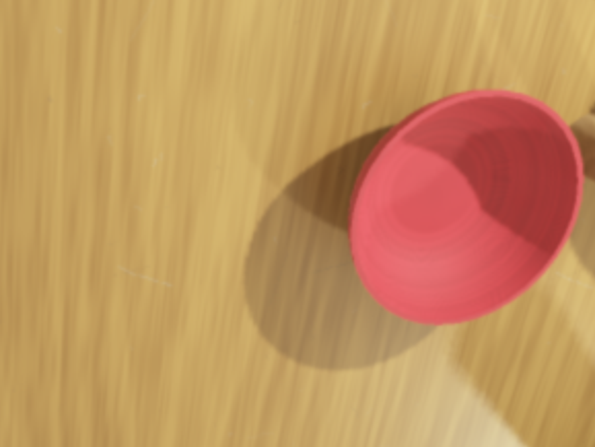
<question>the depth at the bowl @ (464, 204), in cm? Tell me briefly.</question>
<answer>The range from the camera to the bowl @ (464, 204) is 48.6 centimeters.</answer>
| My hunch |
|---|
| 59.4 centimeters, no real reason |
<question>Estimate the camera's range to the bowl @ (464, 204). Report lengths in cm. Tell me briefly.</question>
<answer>Relative to the camera, the bowl @ (464, 204) sits at a depth of 48.6 centimeters.</answer>
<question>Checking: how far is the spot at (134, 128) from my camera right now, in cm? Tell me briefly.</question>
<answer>The distance from the camera to the spot at (134, 128) is 40.8 centimeters.</answer>
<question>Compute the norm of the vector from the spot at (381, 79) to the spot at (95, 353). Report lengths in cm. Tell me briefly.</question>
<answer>Going straight from the spot at (381, 79) to the spot at (95, 353) covers 21.5 centimeters.</answer>
